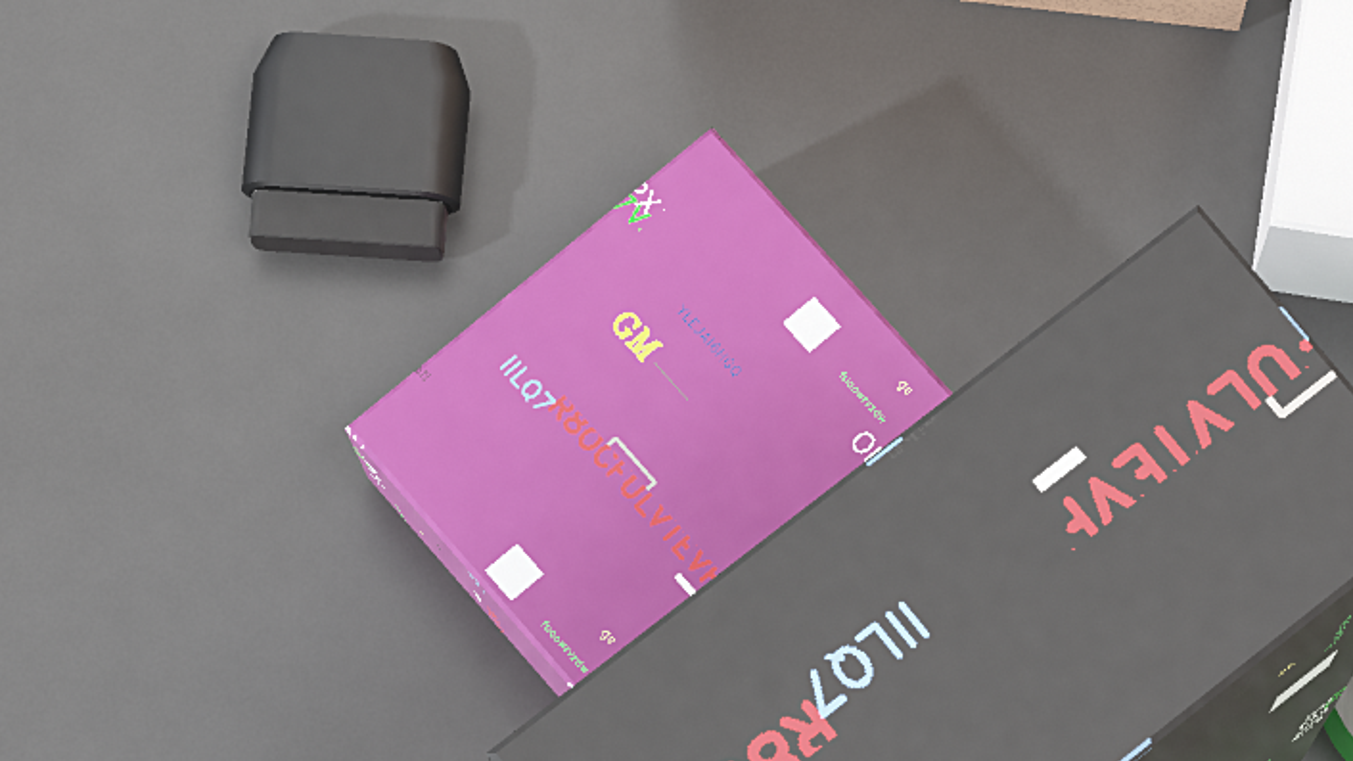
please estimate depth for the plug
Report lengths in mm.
Close to 599 millimetres.
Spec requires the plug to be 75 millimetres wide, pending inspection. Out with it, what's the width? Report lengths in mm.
Probably around 33 millimetres.
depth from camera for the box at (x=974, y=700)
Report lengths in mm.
Approximately 412 millimetres.
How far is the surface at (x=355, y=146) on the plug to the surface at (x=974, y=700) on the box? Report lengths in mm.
Around 223 millimetres, point to point.
